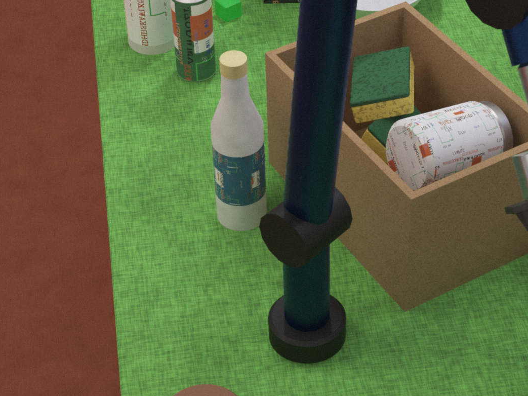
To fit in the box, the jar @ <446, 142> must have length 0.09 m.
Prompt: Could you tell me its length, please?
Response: 0.14 m.

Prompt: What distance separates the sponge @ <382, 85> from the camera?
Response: 1.57 m.

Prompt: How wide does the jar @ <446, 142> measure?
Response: 0.07 m.

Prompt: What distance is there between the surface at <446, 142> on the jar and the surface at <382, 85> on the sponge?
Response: 0.14 m.

